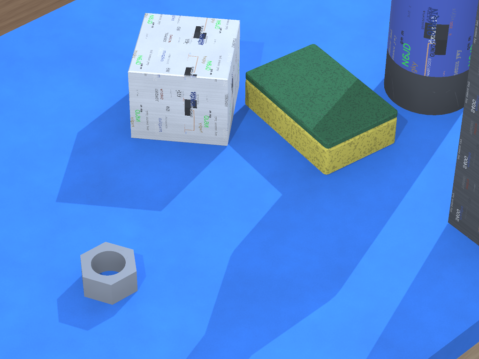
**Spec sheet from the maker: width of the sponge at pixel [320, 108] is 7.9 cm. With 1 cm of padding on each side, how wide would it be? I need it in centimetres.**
9.9 cm

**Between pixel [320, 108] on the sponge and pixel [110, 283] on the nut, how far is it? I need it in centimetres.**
approx. 23.8 cm

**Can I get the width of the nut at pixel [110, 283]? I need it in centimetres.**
approx. 3.8 cm

